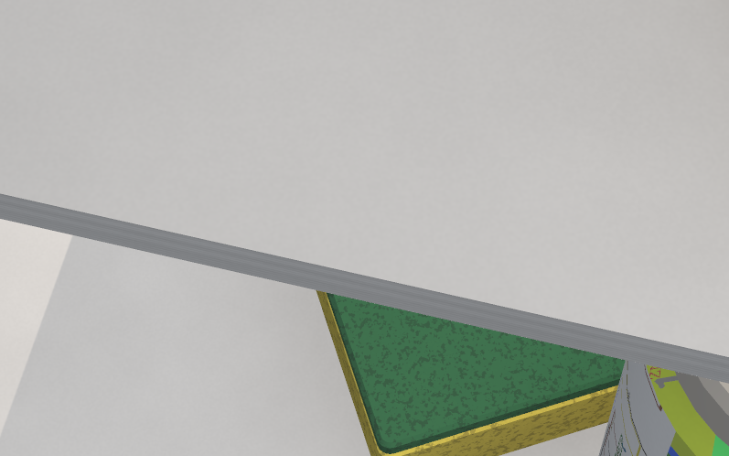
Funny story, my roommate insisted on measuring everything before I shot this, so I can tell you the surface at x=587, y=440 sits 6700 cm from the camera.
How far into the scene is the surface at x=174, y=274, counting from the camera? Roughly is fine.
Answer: Roughly 47 cm from the viewpoint.
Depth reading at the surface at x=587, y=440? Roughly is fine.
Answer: Roughly 45 cm. The 6700 cm figure must have the wrong number or unit.
